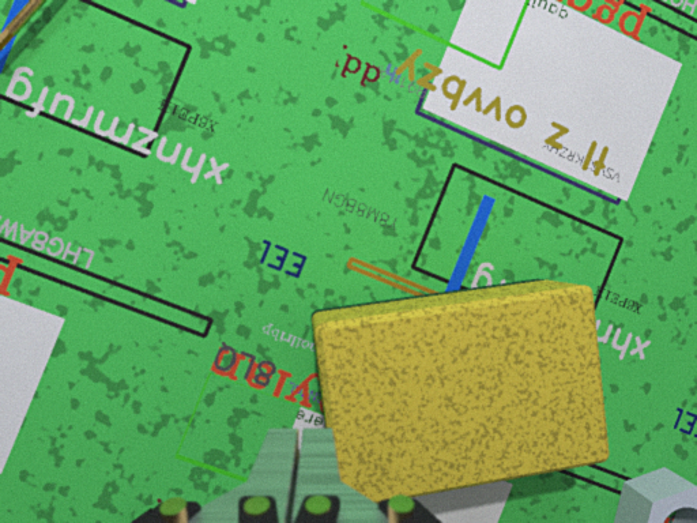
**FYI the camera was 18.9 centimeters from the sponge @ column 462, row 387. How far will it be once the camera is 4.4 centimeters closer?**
14.5 centimeters

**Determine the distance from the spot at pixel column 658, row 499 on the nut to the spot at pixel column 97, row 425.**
24.4 centimeters

